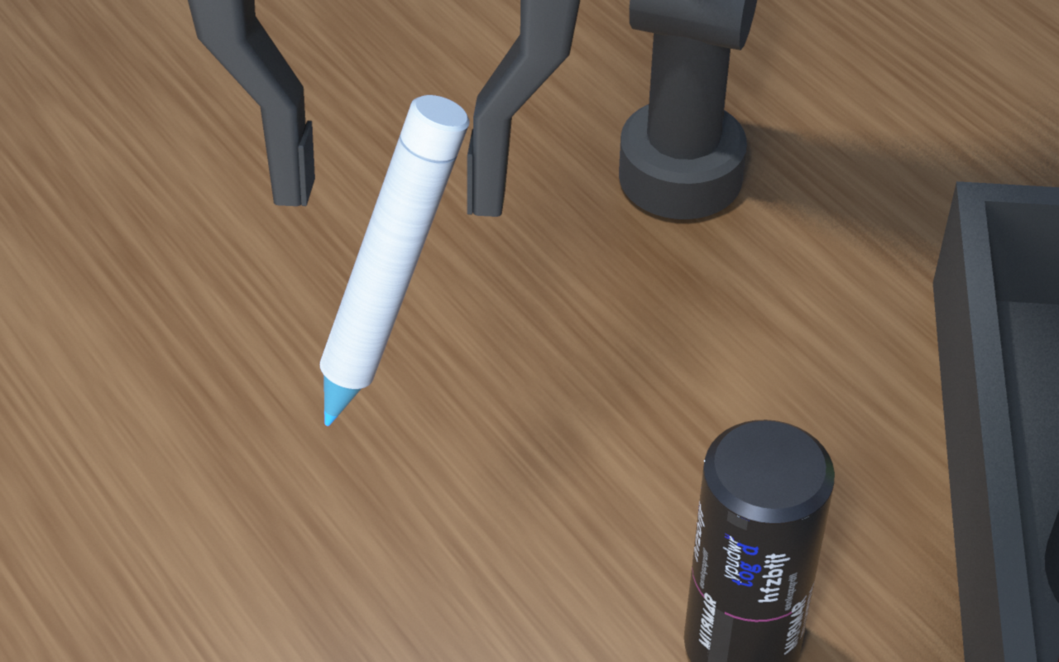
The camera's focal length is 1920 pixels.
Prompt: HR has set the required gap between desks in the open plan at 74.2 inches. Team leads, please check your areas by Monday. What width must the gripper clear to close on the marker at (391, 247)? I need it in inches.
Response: 0.6 inches

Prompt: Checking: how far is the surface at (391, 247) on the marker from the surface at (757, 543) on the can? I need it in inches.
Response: 11.7 inches

